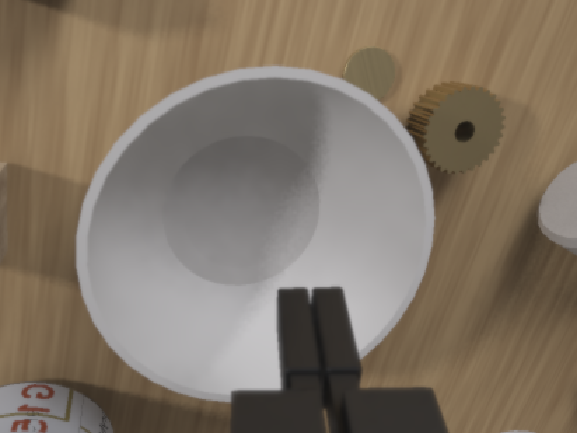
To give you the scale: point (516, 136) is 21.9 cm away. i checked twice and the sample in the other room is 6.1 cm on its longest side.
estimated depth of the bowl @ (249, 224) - 19.6 cm
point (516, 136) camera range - 21.9 cm
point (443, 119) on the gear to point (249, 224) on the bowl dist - 7.9 cm
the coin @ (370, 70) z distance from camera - 18.9 cm
